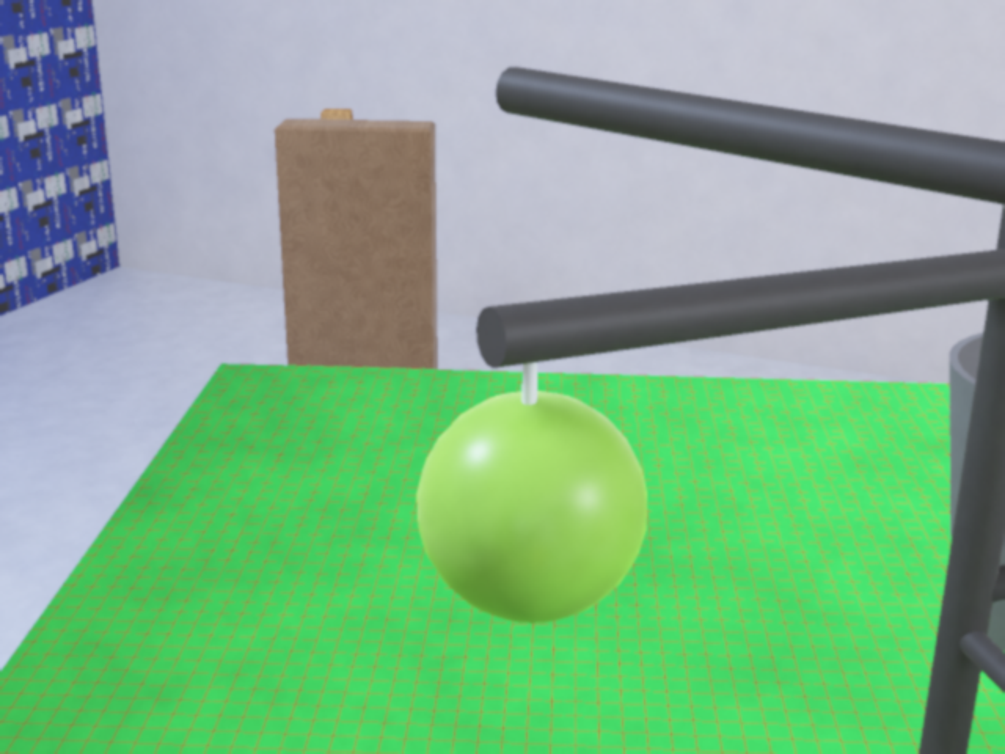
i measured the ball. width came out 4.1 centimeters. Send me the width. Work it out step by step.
Actual size ≈ 4.1 cm (your figure)
So the width is 4.1 cm.
